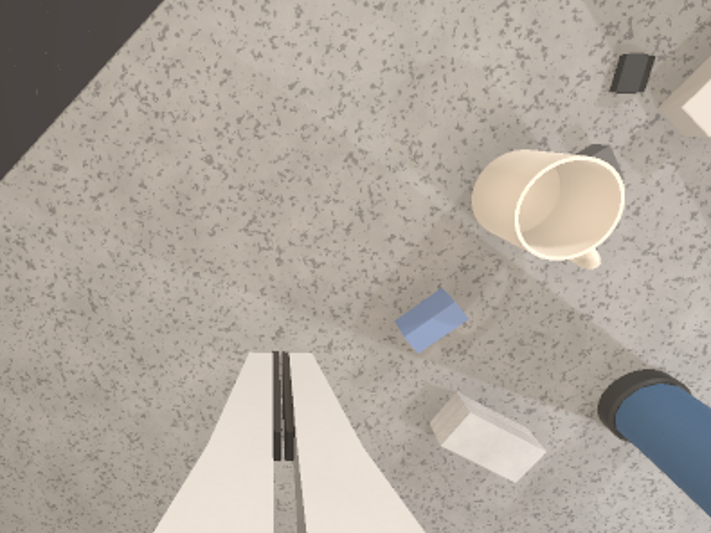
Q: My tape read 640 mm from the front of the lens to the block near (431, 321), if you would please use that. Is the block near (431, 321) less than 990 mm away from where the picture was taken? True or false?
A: true
